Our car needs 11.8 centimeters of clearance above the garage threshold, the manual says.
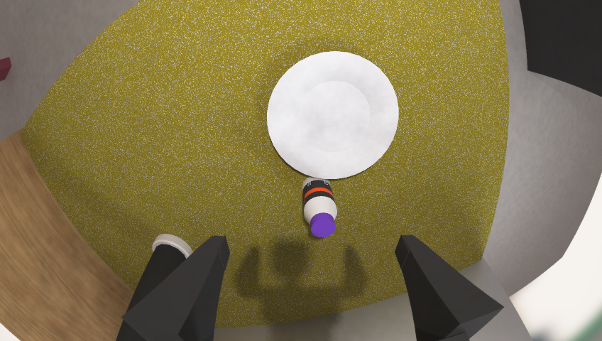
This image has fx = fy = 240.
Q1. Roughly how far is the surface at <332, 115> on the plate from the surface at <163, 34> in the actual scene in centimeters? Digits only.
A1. 25.7

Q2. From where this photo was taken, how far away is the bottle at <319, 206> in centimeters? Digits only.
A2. 29.2

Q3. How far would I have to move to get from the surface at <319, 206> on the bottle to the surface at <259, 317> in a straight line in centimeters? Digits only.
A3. 48

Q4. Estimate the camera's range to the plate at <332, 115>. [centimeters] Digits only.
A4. 30.6

